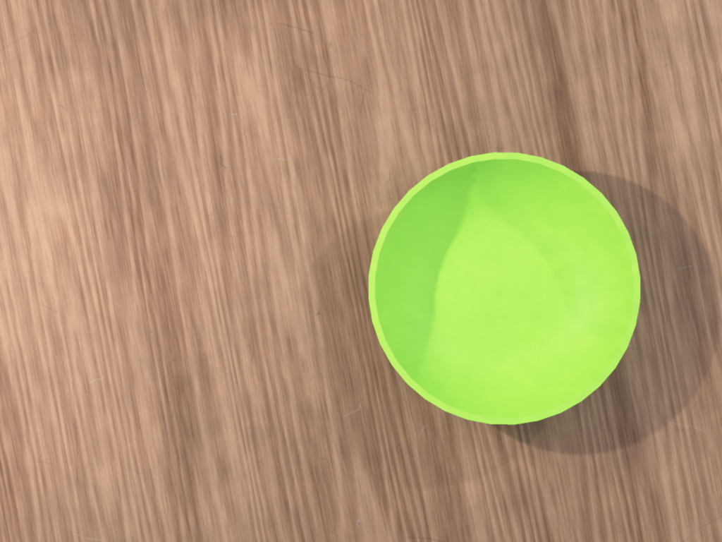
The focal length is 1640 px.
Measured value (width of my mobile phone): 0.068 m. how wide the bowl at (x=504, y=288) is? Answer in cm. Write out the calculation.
Depth ≈ 76.7 cm
Endpoints: (369, 288), (639, 288)
Apparent span = 639 - 369 = 270 px
Real span = depth · apparent span / focal length = 76.7 · 270 / 1640 = 12.6 cm
